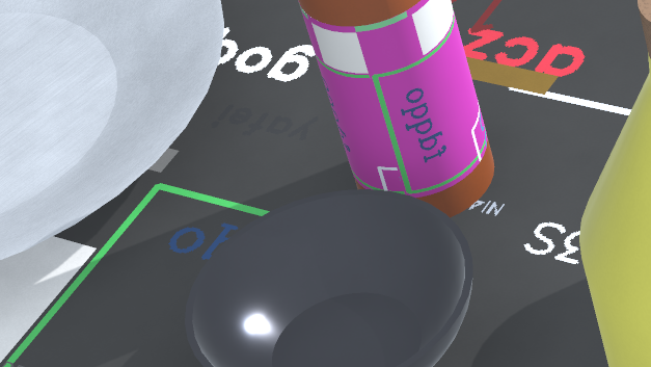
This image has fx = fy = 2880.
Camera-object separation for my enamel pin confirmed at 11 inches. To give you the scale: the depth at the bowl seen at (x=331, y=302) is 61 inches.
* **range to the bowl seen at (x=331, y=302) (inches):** 61
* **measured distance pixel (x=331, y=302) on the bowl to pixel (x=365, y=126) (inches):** 4
